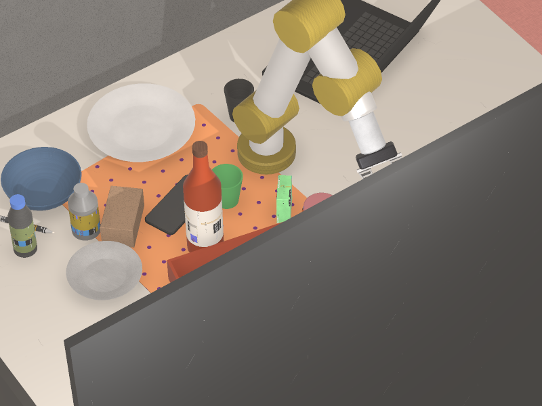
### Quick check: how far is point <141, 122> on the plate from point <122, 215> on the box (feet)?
approx 1 foot

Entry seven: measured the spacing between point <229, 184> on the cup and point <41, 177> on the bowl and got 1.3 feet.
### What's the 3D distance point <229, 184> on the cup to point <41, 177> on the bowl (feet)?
It comes to 1.3 feet.

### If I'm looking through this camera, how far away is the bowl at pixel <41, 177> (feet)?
13 feet.

